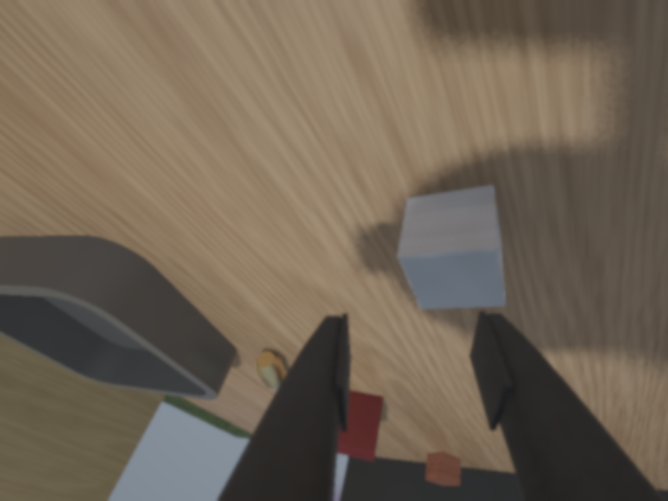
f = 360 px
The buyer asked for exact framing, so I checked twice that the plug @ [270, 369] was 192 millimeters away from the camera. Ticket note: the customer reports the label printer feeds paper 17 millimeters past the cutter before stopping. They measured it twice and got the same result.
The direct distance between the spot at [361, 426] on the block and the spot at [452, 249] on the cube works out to 166 millimeters.
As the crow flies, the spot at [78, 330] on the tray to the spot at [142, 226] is 134 millimeters.
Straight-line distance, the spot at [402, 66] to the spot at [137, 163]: 84 millimeters.
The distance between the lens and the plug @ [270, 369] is 192 millimeters.
